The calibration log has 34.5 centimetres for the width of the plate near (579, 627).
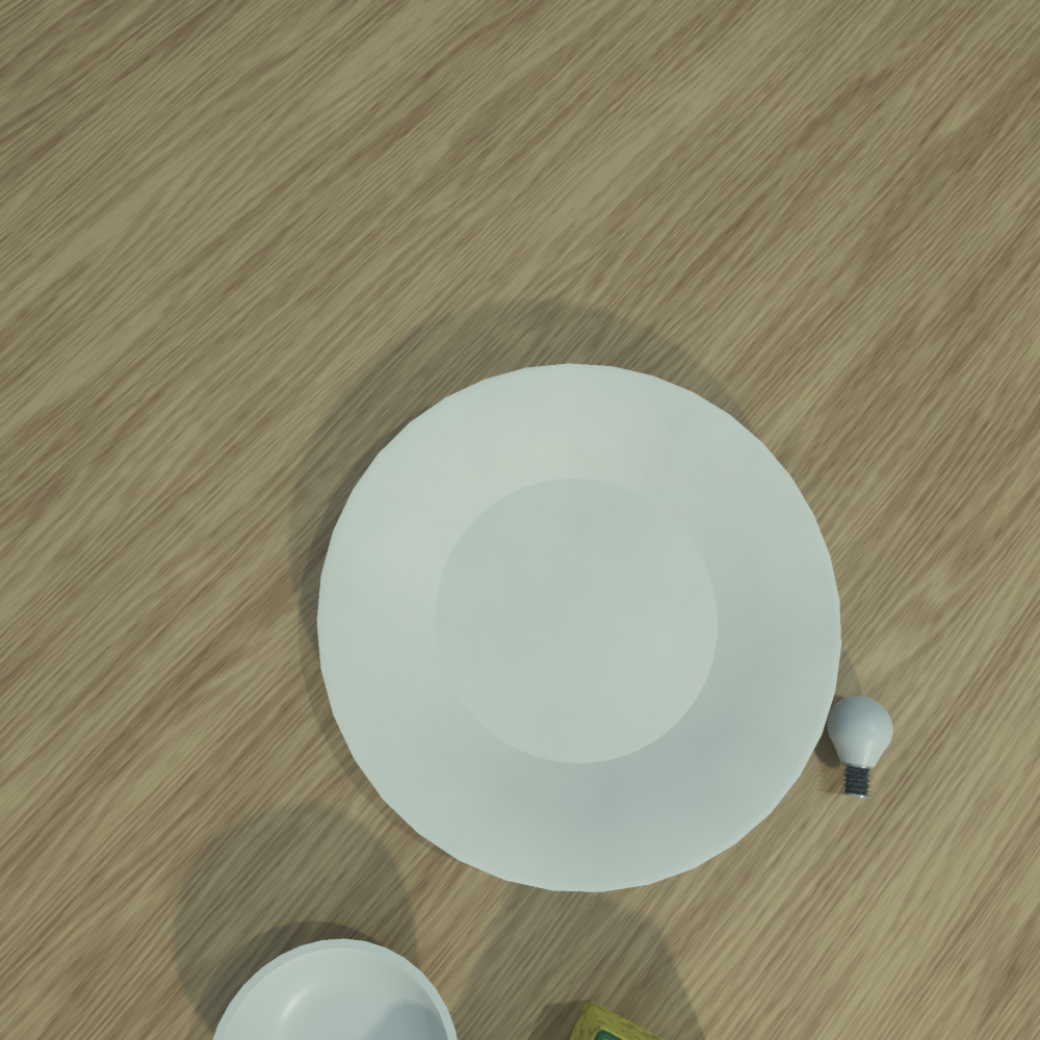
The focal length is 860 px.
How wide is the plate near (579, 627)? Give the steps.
Actual size ≈ 34.5 cm, as given
So the width is 34.5 cm.
